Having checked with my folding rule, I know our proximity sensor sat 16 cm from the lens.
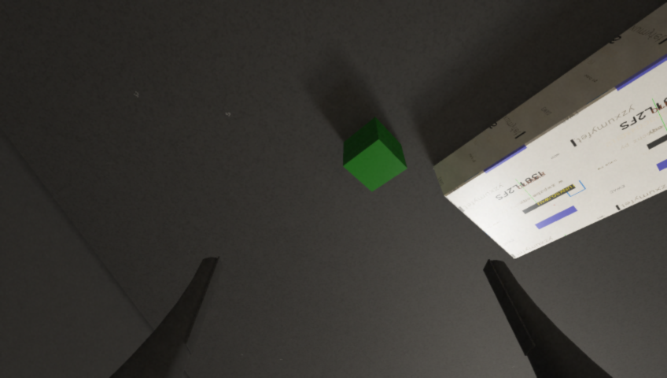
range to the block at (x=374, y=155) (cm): 15.5
